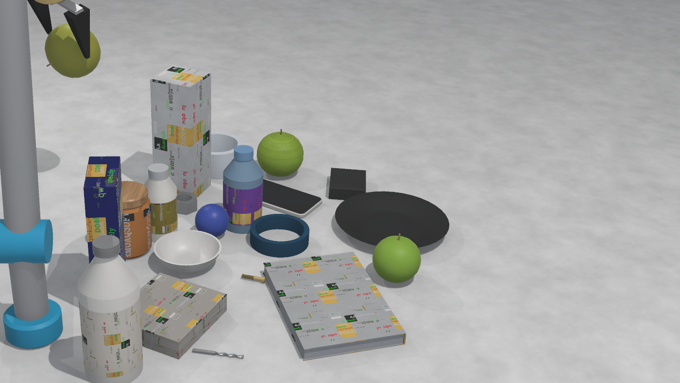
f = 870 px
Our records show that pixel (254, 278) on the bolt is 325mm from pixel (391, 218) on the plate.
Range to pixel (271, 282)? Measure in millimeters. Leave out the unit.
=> 1379
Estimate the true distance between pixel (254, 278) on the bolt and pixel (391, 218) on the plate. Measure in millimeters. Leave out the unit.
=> 325
